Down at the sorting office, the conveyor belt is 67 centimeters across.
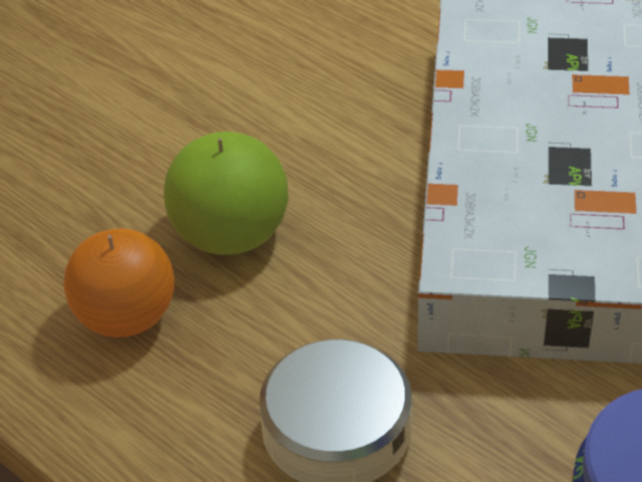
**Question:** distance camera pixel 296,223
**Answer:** Its depth is about 97 centimeters.

